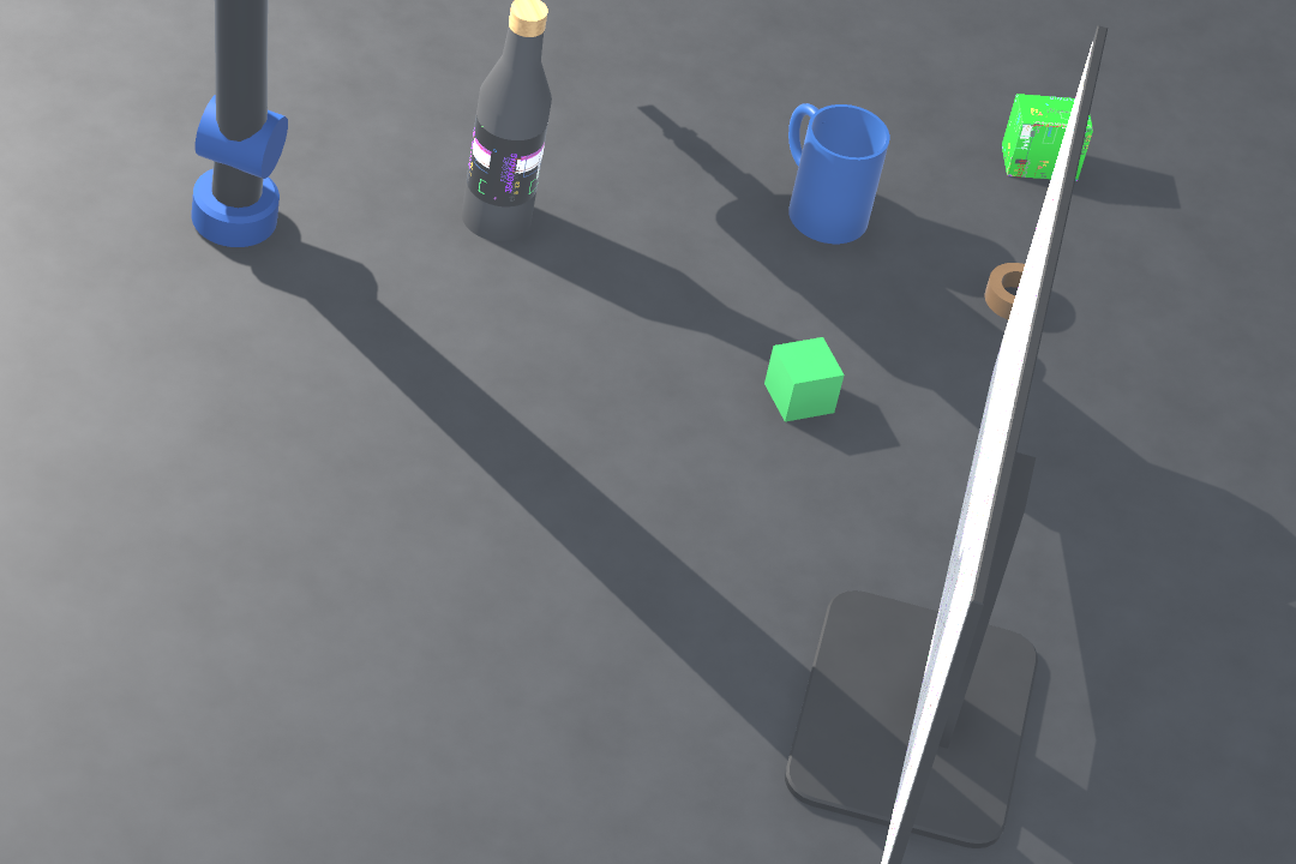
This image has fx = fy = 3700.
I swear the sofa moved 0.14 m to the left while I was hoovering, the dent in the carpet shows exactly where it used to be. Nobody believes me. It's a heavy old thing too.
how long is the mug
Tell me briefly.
It comes to about 0.12 m.
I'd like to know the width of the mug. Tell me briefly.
It's about 0.07 m across.
